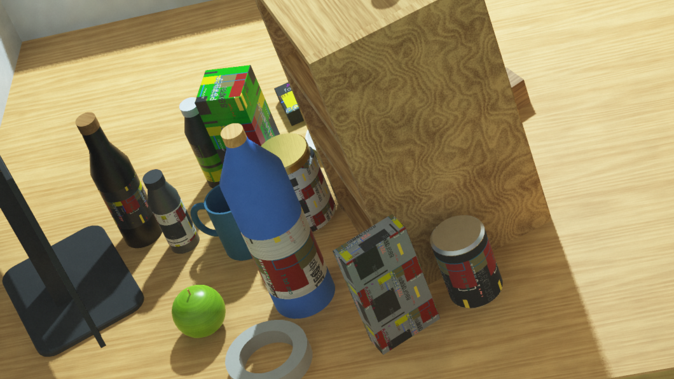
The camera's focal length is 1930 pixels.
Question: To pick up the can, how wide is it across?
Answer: My estimate is 0.07m.

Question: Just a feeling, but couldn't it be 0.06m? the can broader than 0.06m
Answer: yes

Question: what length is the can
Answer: Around 0.13m, longest side.

